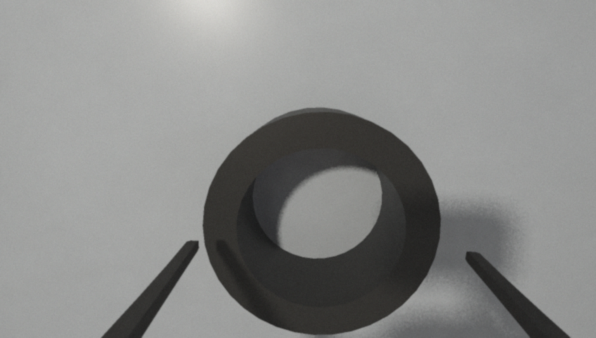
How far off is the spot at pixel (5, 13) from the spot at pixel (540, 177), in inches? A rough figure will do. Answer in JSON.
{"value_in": 12}
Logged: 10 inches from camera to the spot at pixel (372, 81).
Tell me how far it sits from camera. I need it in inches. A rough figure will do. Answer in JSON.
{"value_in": 10}
